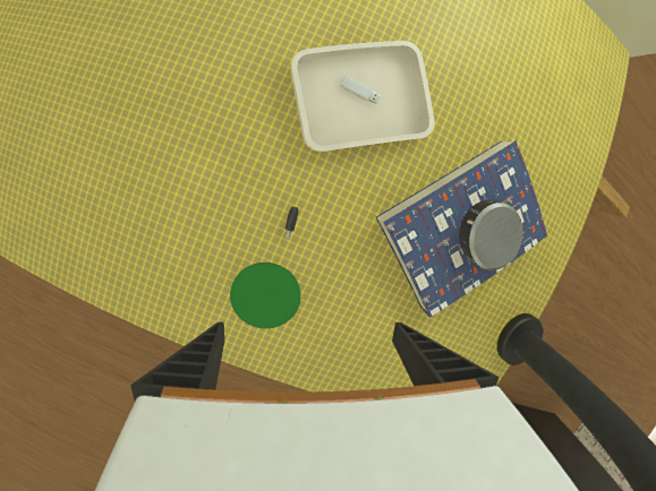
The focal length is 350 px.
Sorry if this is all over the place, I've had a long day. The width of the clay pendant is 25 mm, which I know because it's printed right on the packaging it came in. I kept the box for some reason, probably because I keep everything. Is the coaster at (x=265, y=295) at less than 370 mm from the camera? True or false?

False

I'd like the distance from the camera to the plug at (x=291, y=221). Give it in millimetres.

424 mm

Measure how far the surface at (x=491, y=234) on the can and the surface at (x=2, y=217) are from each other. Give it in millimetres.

681 mm

